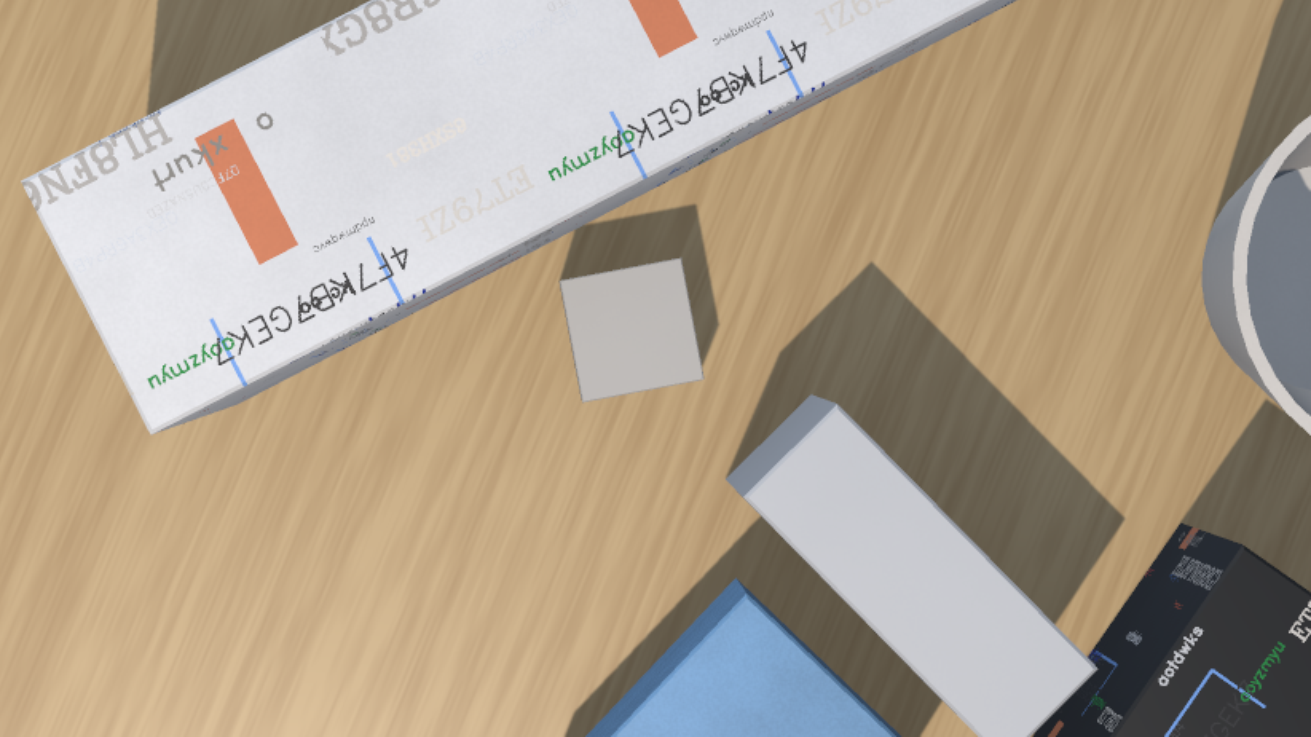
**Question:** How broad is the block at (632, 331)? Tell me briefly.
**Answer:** Somewhere near 0.029 m.

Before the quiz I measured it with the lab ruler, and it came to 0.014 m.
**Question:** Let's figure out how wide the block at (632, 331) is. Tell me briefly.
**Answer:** 0.014 m

